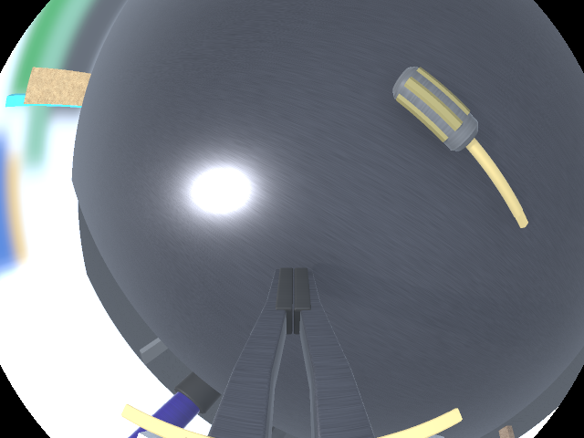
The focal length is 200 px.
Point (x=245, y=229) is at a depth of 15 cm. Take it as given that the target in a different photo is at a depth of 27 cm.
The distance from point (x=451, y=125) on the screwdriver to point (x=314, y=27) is 11.8 cm.
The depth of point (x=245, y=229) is 15 cm.
